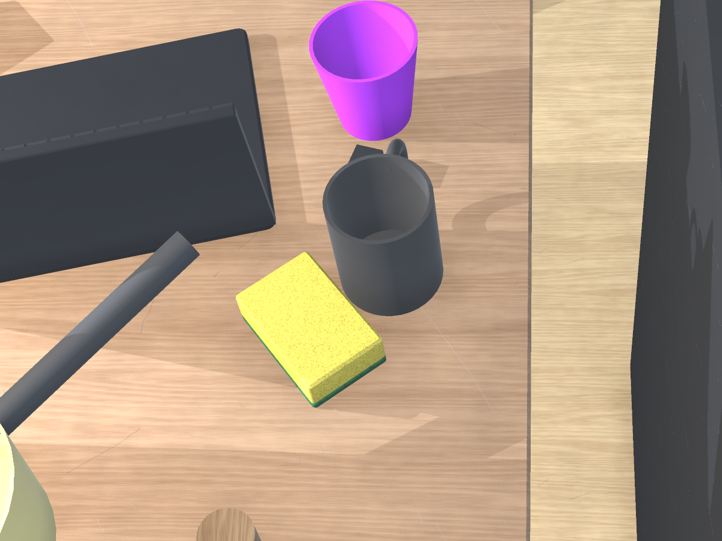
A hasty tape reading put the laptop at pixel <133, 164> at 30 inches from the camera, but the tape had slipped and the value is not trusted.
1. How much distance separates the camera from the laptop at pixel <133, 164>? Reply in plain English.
Approximately 36.2 inches.
